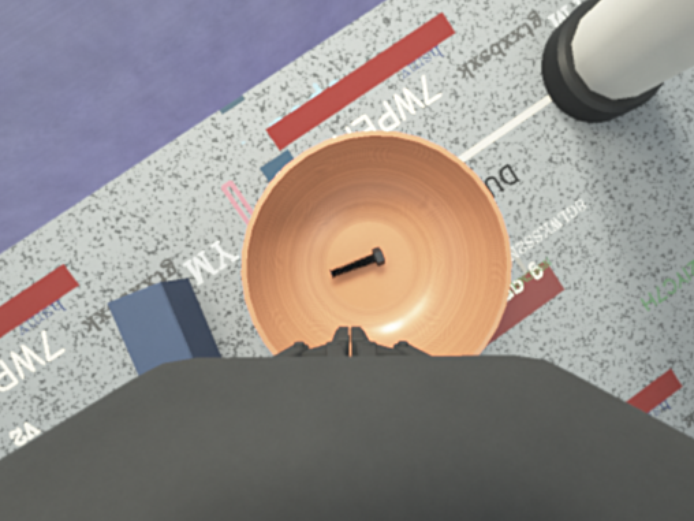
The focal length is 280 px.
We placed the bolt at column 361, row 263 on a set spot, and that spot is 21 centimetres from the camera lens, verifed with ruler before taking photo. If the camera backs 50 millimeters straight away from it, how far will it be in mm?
260 millimeters.
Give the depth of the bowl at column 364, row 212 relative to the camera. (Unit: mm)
About 218 millimeters.
